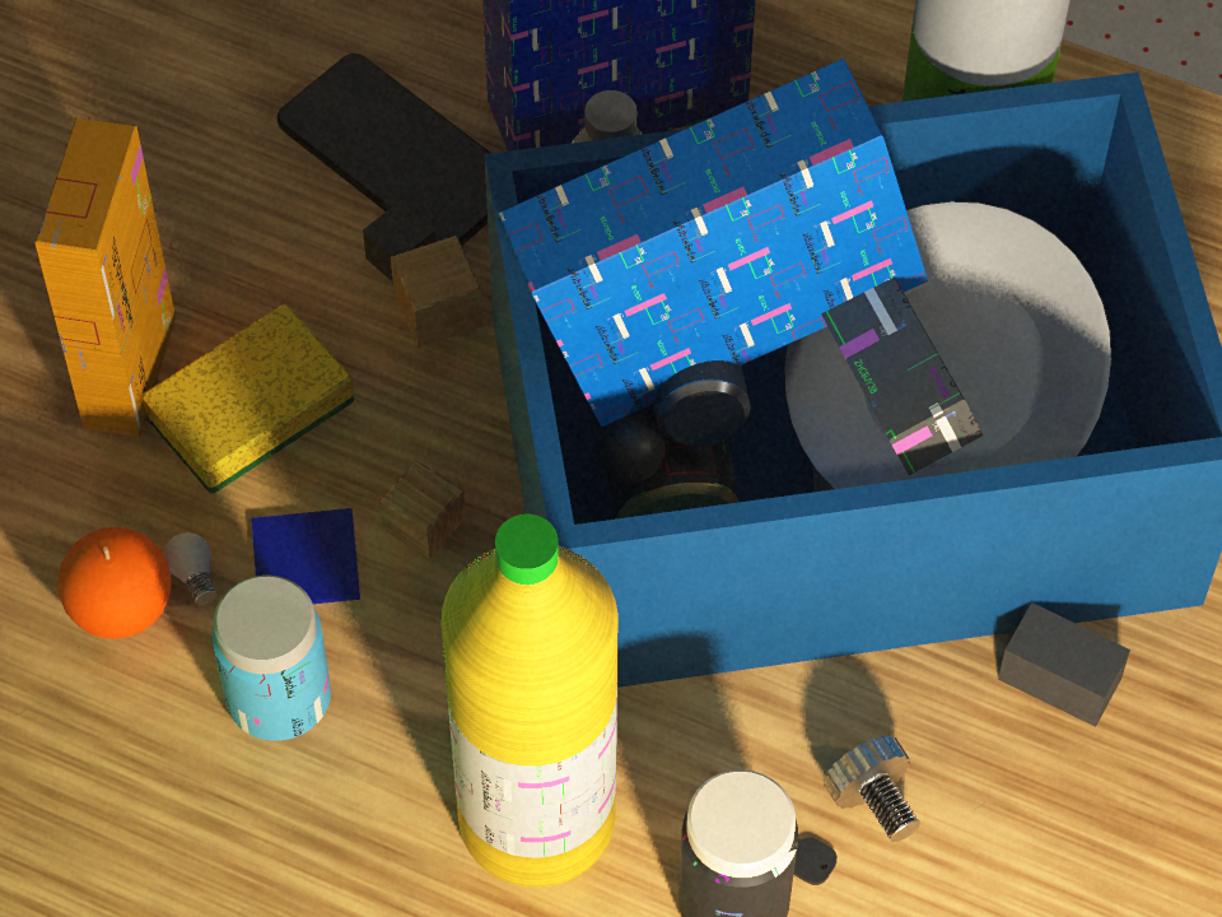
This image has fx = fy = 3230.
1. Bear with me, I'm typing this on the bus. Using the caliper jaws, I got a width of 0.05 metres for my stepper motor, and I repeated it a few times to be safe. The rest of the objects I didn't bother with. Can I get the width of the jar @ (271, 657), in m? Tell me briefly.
Edge to edge, the jar @ (271, 657) spans 0.06 metres.
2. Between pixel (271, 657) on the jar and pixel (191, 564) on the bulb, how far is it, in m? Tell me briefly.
From pixel (191, 564) on the bulb to pixel (271, 657) on the jar it is 0.14 metres.
